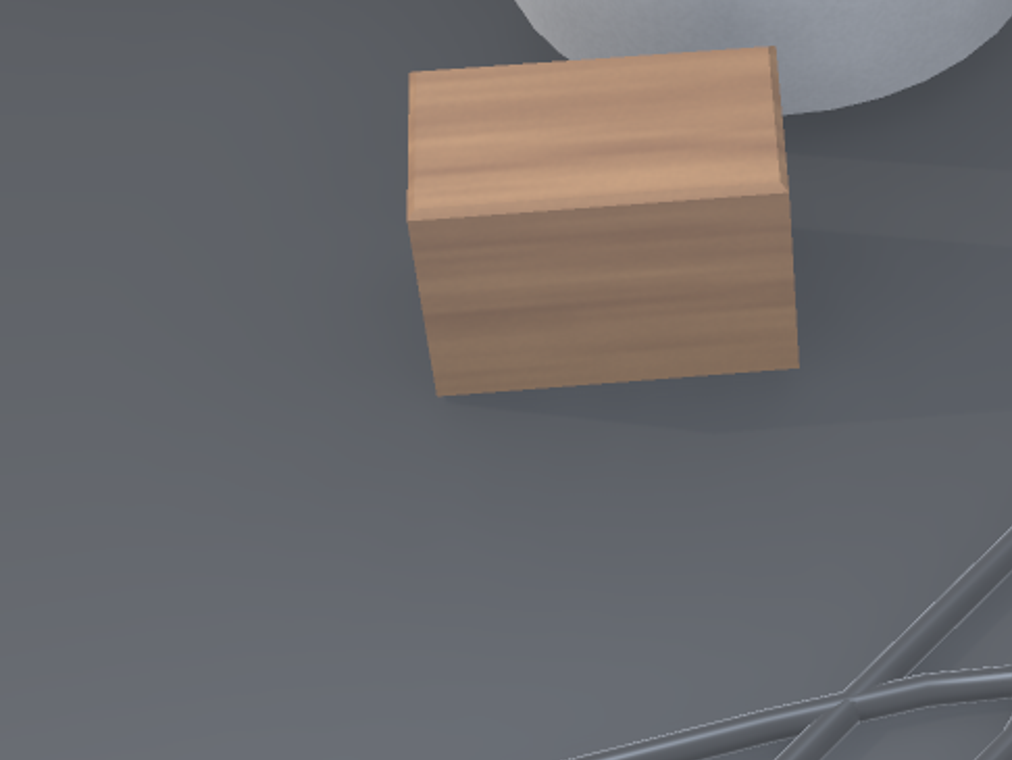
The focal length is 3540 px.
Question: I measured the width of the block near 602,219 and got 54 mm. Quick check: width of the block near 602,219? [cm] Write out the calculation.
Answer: Physical size = 5.4 cm (your figure)
Answer: 5.4 cm
